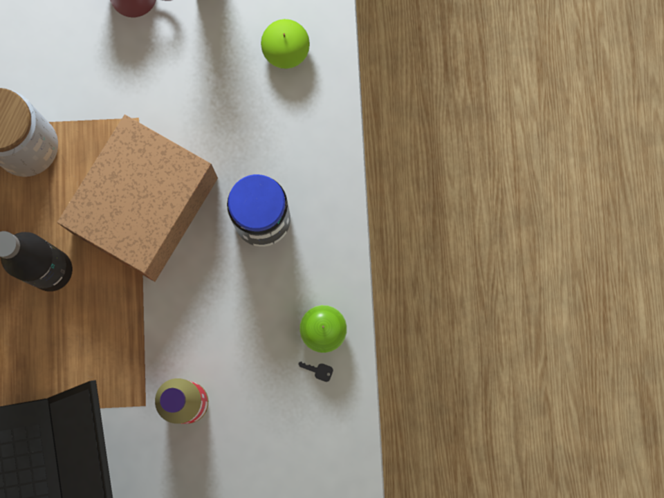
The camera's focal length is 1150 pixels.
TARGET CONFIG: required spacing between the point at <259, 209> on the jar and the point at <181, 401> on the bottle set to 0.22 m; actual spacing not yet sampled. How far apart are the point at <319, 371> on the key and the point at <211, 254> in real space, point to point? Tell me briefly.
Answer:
I'd say 0.22 m.
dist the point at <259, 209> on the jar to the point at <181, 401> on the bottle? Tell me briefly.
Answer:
Roughly 0.26 m.
